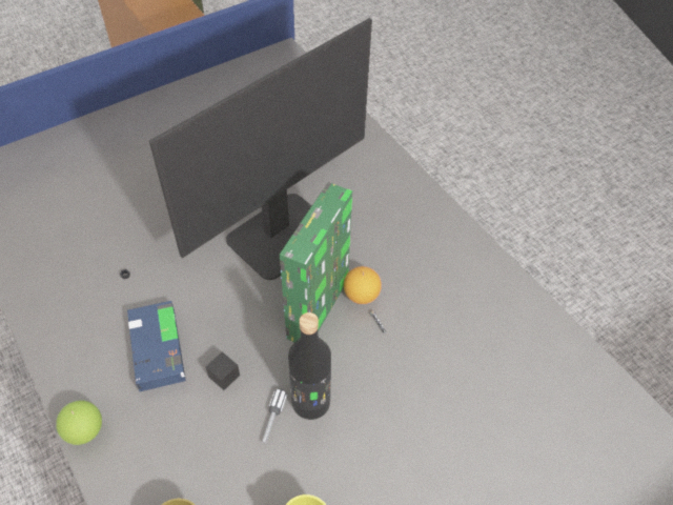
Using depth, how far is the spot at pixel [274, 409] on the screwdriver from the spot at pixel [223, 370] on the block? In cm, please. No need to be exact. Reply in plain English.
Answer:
Straight-line distance, the spot at pixel [274, 409] on the screwdriver to the spot at pixel [223, 370] on the block: 13 centimetres.
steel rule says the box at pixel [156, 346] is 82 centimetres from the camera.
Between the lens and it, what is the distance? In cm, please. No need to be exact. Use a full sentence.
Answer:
In camera coordinates, the box at pixel [156, 346] has a depth of 82 centimetres.
